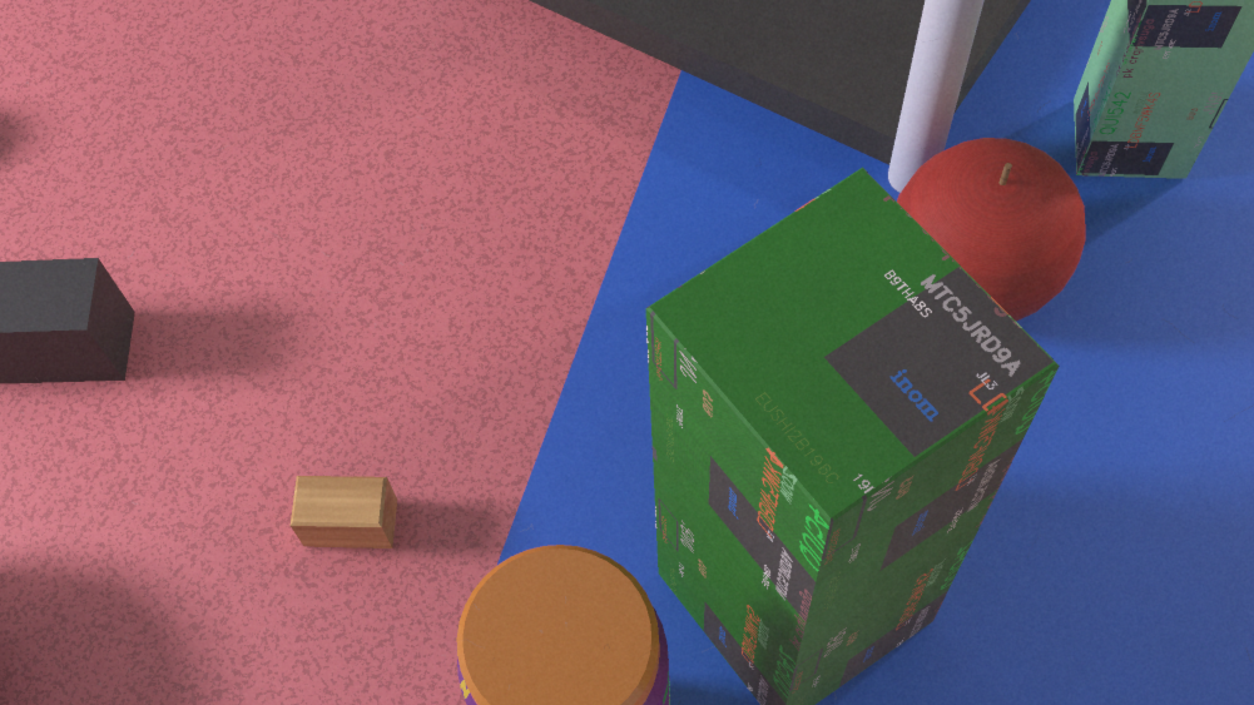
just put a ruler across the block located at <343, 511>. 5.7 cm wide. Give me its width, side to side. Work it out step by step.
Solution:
Real span ≈ 5.7 cm (your figure)
Answer: 5.7 cm
